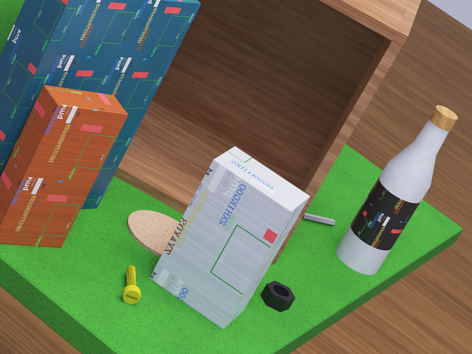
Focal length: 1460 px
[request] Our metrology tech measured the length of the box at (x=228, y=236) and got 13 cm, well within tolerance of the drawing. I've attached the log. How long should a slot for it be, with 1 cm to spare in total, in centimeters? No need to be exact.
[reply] 14
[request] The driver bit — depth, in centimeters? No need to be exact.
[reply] 144
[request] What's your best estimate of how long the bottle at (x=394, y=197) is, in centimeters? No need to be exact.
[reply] 18
